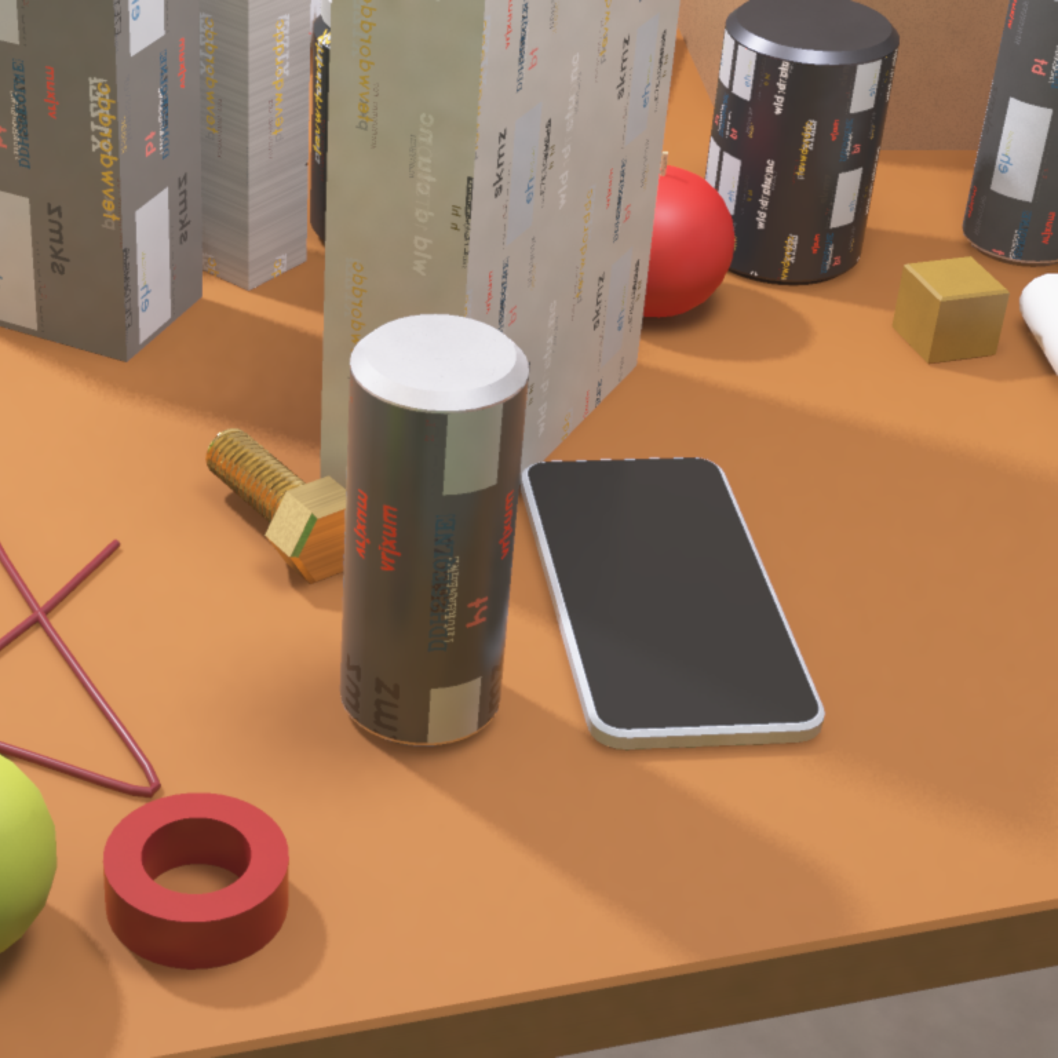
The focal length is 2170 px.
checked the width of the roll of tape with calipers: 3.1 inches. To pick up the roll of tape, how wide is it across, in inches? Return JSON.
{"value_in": 3.1}
